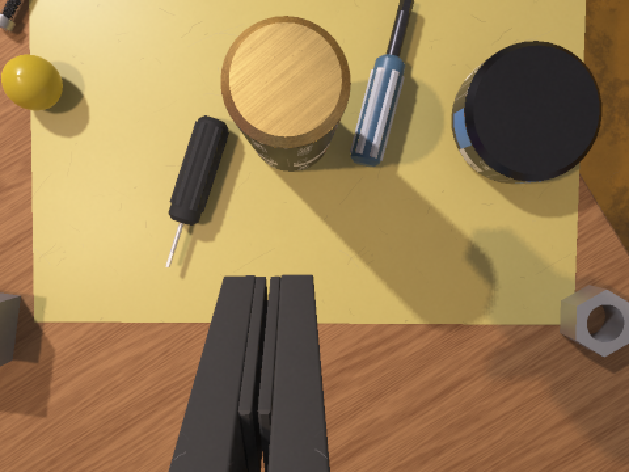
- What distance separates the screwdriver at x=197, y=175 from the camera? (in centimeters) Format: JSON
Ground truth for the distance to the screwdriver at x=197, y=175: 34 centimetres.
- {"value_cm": 34}
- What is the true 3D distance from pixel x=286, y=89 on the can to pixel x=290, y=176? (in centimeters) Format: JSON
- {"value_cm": 14.8}
